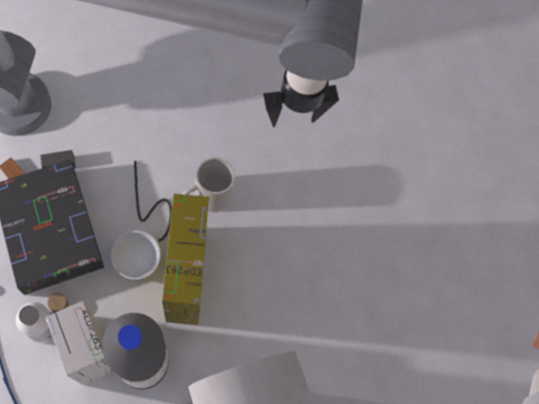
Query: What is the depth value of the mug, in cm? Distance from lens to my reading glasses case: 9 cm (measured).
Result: 134.5 centimetres.
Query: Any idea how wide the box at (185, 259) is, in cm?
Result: 5.5 centimetres.
